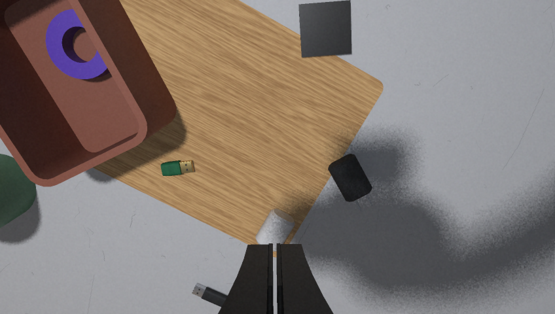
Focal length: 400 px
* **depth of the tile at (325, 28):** 37.5 cm
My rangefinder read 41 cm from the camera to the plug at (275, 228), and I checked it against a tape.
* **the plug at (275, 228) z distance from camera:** 41 cm
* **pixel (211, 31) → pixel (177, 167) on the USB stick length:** 13.8 cm
